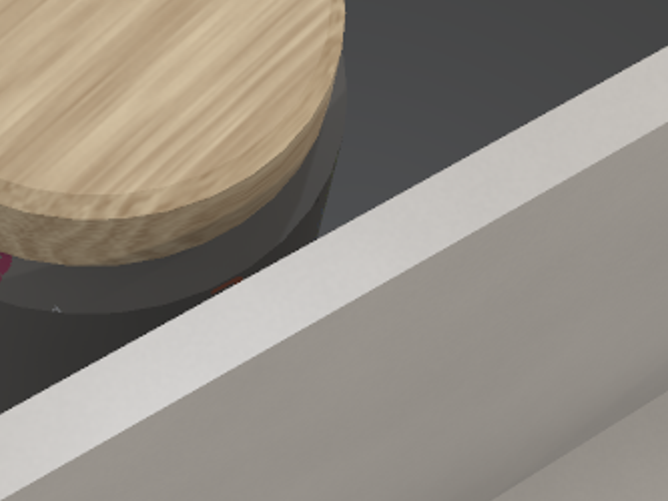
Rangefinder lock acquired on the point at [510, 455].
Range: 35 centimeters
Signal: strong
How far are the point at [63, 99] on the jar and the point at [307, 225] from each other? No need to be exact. I get 4 centimeters.
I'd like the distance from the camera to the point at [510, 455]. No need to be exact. That's 35 centimeters.
